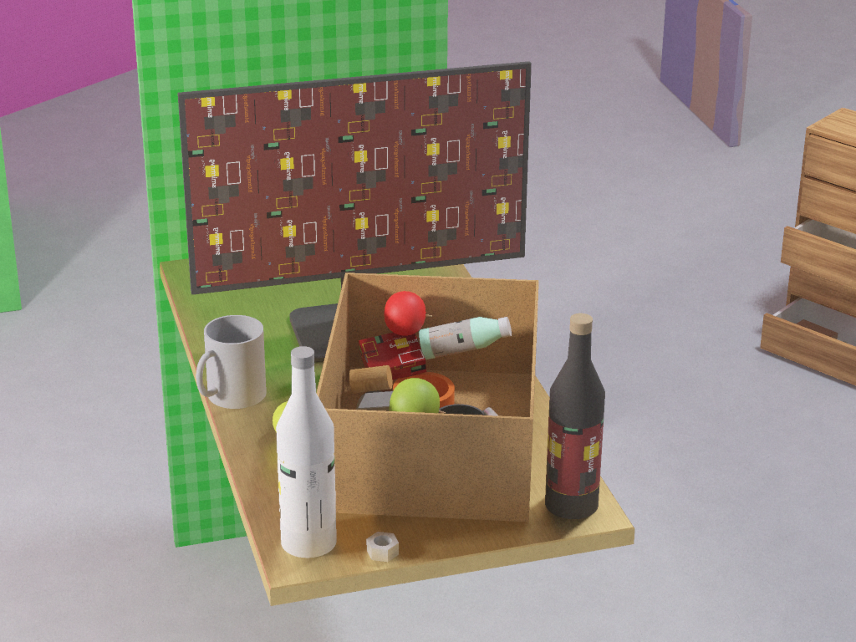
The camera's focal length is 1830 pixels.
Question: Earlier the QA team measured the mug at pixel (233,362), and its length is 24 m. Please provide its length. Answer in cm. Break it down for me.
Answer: 24 m can't be right, so I'll go by the picture.
Distance from the camera ~ 282.2 cm
Edges: (228, 315), (232, 408)
Span in pixels = sqrt((232 - 228)**2 + (408 - 315)**2) = 93 px
Real span = distance from the camera * span in pixels / focal length = 282.2 * 93 / 1830 = 14.3 cm
